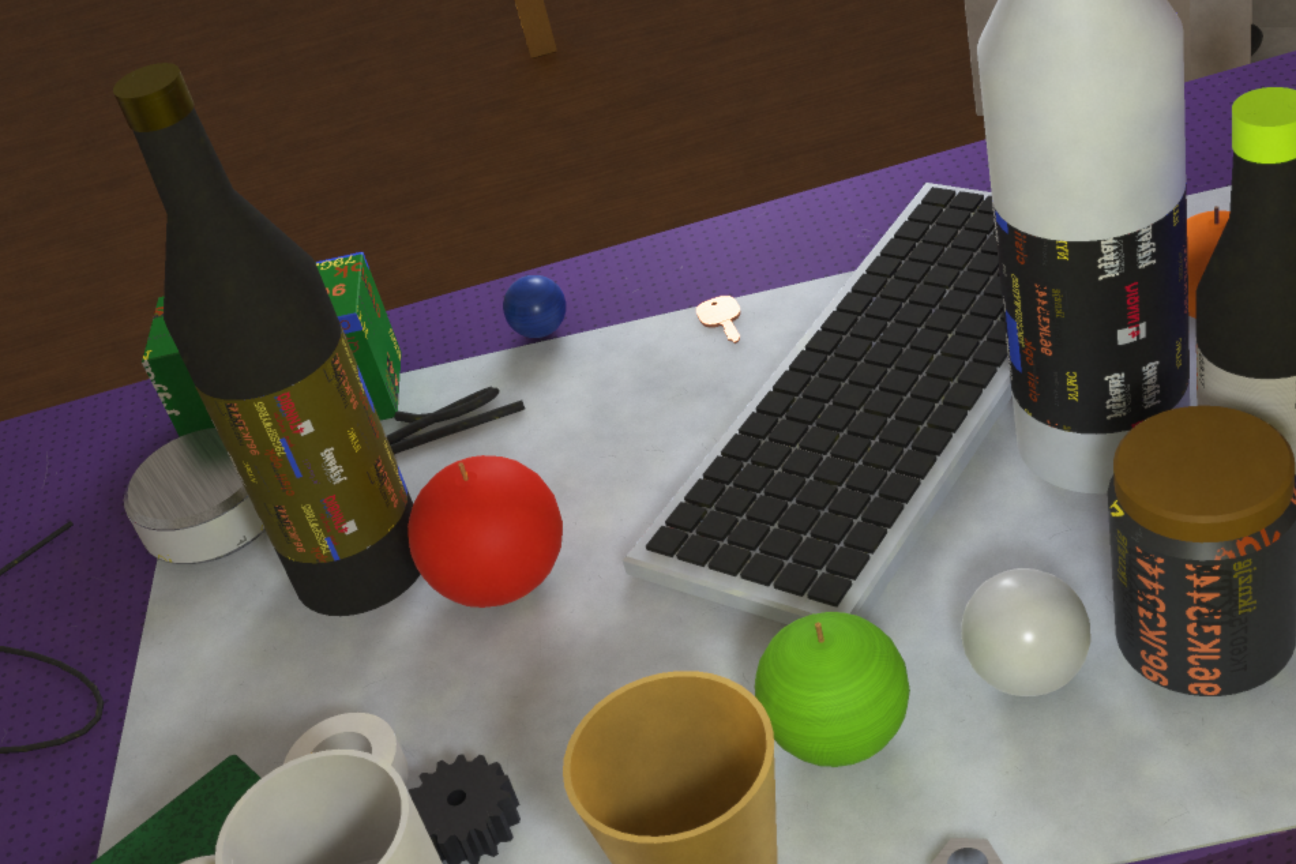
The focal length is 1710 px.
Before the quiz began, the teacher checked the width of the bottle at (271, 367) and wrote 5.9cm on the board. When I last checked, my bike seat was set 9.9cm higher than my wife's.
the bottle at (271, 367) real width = 5.9cm
